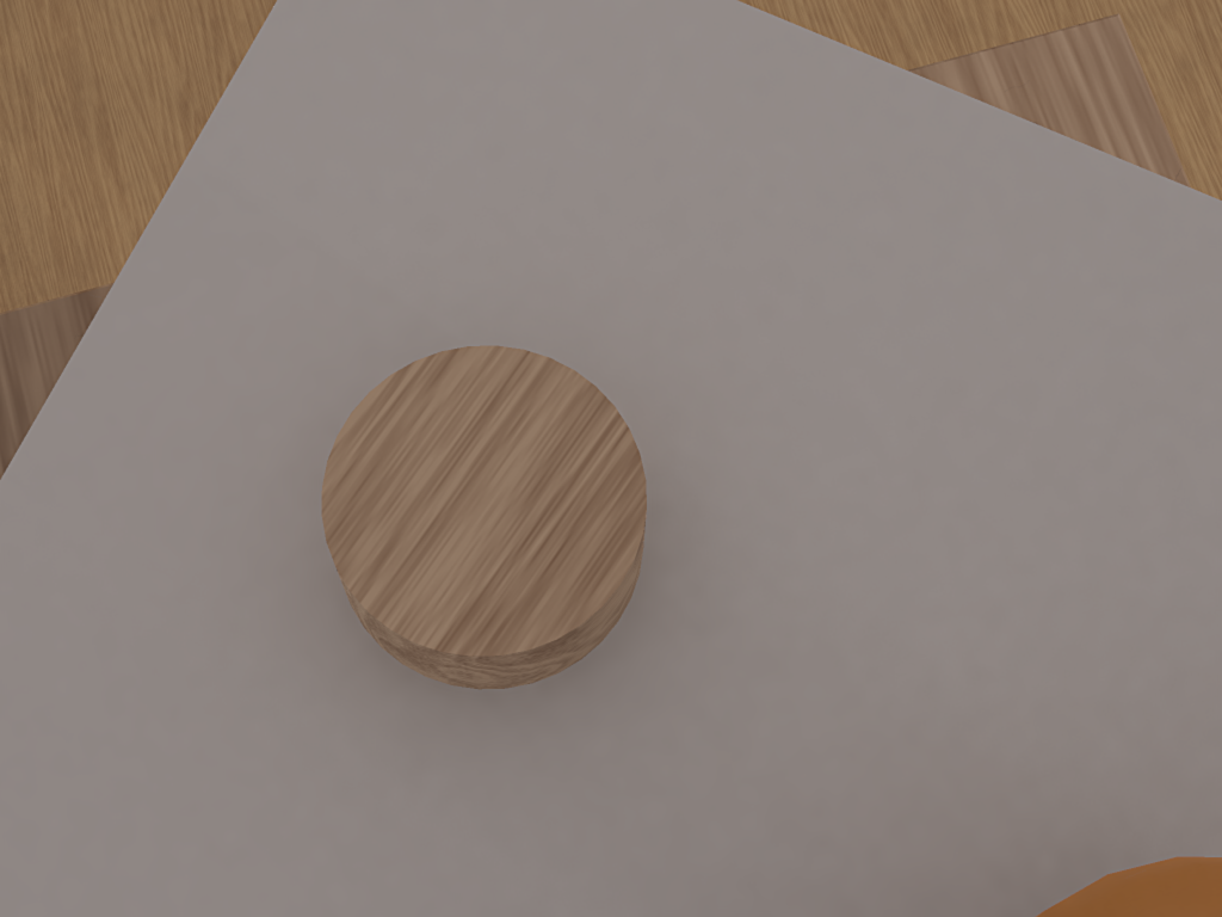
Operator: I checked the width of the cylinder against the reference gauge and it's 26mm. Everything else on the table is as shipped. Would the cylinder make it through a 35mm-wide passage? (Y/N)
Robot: Y.
